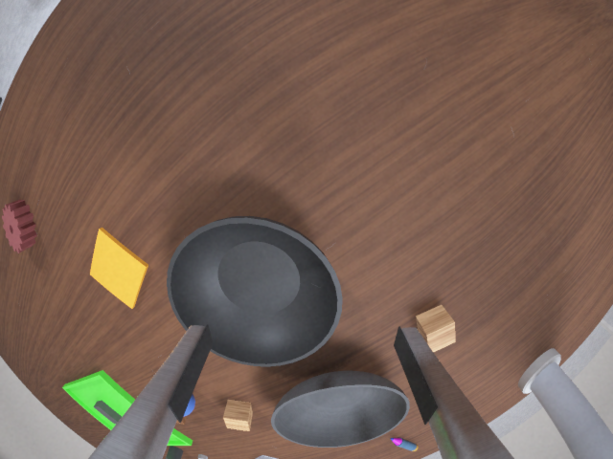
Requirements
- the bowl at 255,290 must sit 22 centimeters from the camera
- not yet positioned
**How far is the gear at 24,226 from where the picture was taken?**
14.8 centimeters.

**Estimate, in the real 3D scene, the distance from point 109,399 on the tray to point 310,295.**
40.1 centimeters.

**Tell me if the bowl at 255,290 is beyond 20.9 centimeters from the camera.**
No.

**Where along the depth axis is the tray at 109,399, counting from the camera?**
25.3 centimeters.

